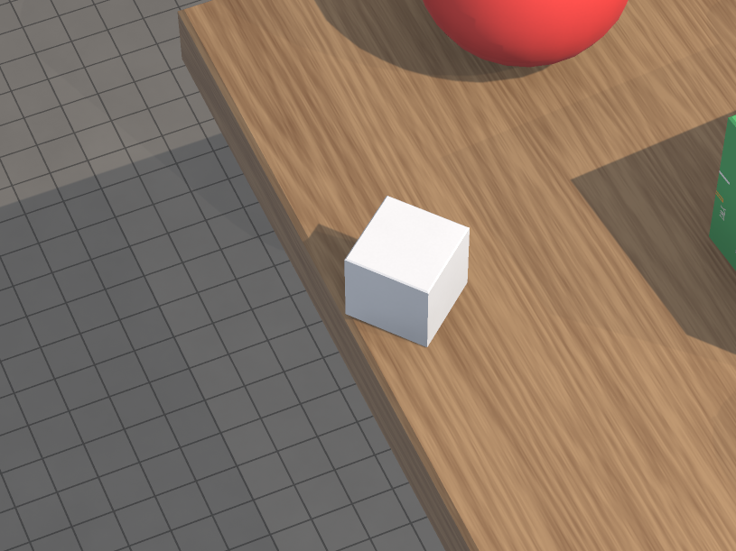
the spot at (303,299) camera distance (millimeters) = 1974
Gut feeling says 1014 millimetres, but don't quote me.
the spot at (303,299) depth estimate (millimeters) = 1974
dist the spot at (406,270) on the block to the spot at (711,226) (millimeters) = 112
